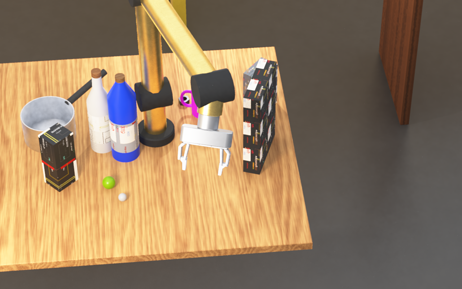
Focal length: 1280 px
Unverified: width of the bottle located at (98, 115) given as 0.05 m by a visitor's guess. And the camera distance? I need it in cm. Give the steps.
Actual size ≈ 6.4 cm
Endpoints: (87, 111), (107, 110)
Size in pixels = √((107 - 87)² + (111 - 110)²) = 20 px
Depth = focal length · actual size / size in pixels = 1280 · 6.4 / 20 = 409.6 cm
